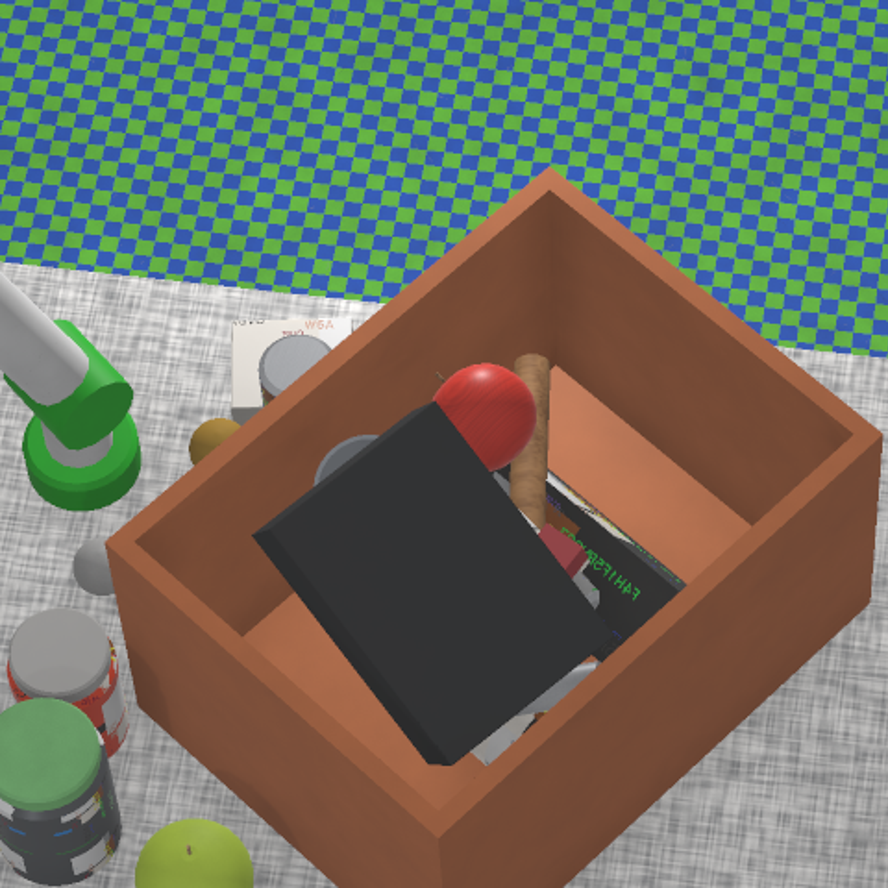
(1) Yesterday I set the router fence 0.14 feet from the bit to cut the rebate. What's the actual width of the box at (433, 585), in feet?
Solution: 0.6
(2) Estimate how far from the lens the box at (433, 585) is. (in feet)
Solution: 9.4
